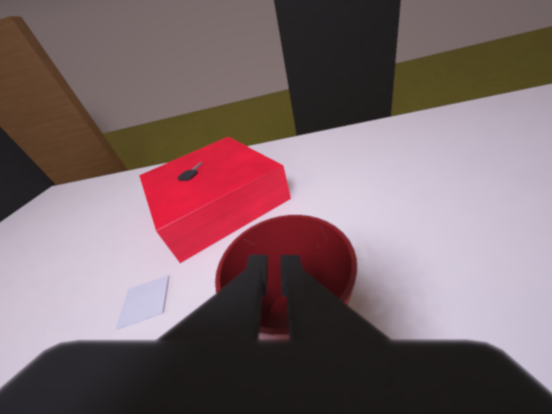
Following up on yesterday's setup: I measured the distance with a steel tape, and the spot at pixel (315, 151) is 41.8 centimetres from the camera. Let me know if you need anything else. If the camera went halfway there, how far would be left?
Going by the figure you gave, it's 20.9 centimetres.
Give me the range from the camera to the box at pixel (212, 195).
The depth is 26.7 centimetres.
